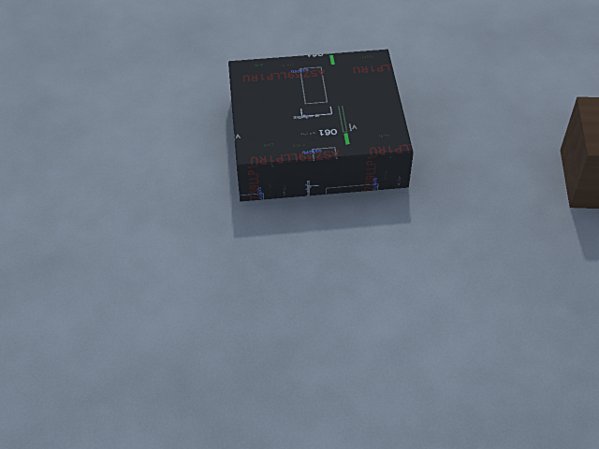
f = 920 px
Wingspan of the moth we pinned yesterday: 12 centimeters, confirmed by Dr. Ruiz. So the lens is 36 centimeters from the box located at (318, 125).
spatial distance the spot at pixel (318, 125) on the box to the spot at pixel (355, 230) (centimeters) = 4
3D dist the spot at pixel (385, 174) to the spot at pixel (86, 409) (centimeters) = 14
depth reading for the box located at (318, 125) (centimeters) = 36
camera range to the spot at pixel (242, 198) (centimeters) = 36
